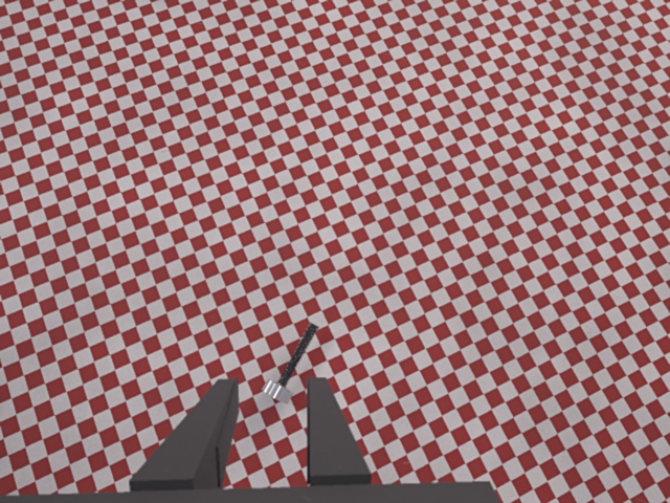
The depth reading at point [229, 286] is 24.6 centimetres.
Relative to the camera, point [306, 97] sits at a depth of 27.9 centimetres.
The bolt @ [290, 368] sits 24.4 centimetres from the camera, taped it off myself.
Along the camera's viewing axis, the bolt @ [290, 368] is 24.4 centimetres out.
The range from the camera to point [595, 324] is 26.8 centimetres.
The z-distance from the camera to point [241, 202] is 27.8 centimetres.
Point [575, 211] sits 28.6 centimetres from the camera.
